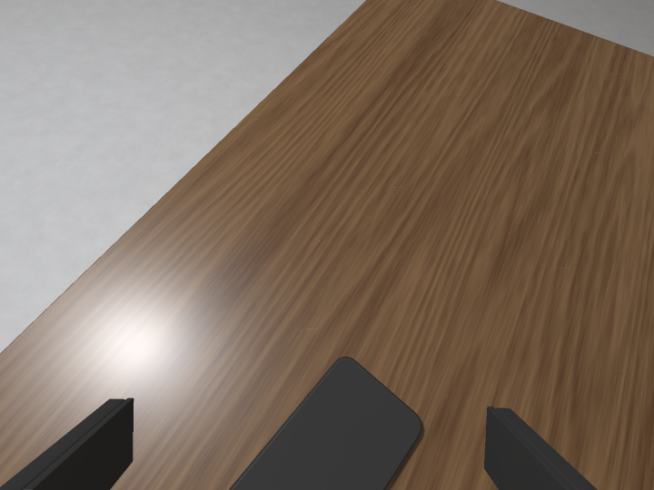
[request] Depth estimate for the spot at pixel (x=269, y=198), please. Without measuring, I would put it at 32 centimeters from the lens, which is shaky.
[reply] 33 centimeters.
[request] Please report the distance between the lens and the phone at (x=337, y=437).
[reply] 24 centimeters.
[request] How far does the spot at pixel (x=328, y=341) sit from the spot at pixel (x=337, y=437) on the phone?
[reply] 6 centimeters.
